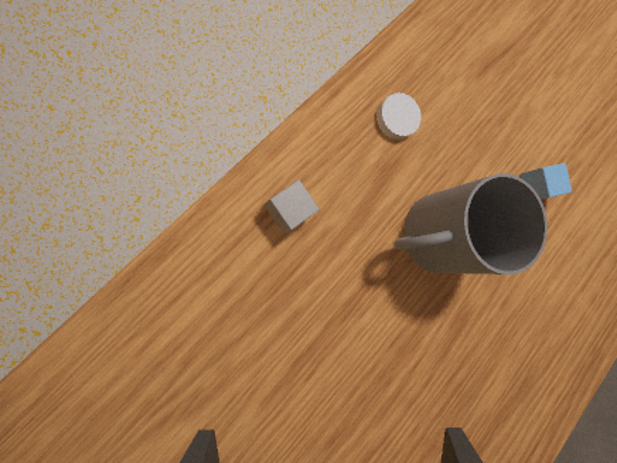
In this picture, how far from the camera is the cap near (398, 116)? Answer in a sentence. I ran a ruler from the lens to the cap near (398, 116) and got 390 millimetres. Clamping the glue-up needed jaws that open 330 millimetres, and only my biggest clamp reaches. The stated value is 390 millimetres.
